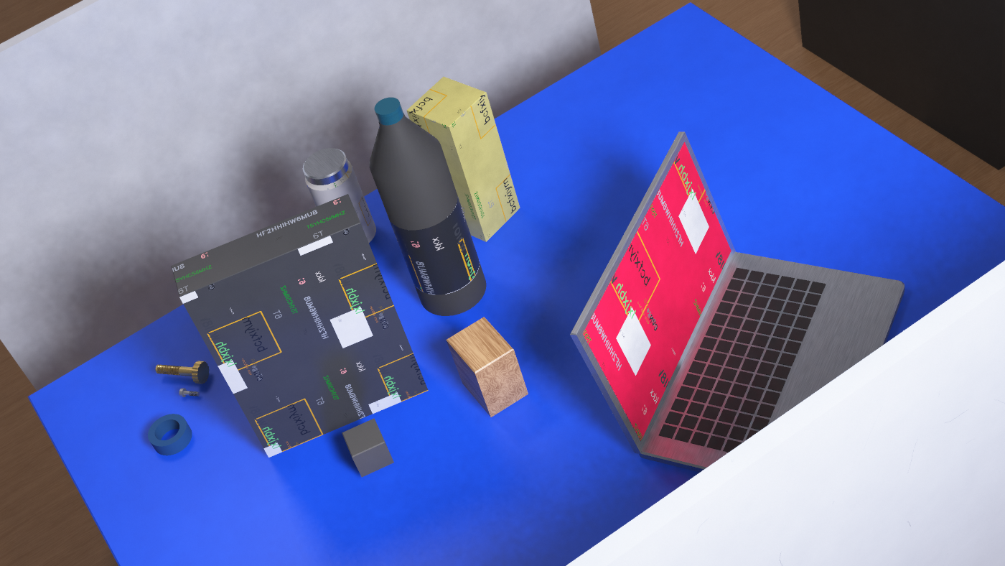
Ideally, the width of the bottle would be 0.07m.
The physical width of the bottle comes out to 0.09m.
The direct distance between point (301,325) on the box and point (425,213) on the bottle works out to 0.21m.
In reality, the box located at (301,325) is 0.21m wide.
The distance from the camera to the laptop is 1.72m.
